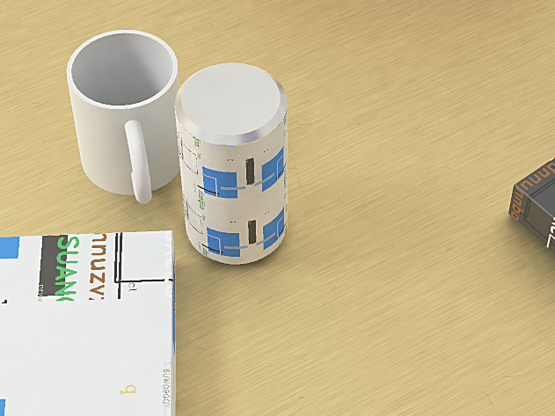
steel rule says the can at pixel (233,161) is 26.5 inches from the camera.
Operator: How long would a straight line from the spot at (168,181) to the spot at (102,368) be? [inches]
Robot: 5.5 inches
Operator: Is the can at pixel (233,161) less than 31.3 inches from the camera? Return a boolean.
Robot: True
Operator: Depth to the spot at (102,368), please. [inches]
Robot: 26.3 inches
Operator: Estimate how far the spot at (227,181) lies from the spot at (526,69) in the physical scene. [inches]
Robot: 9 inches
